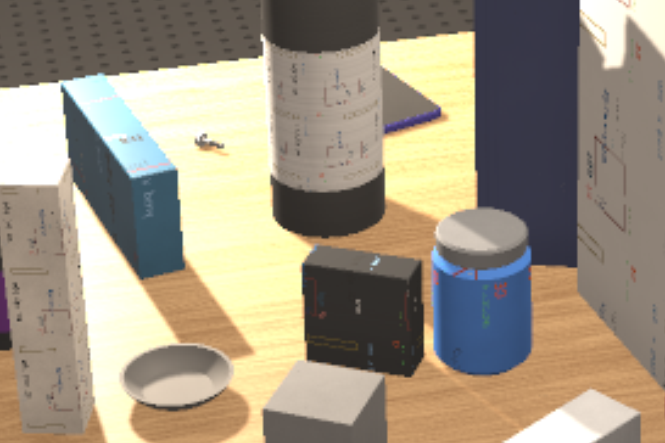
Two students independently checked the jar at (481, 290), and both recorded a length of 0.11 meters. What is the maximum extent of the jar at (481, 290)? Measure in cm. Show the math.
Real span ≈ 11.0 cm (your figure)
No estimate is needed, so the answer is 11.0 cm.
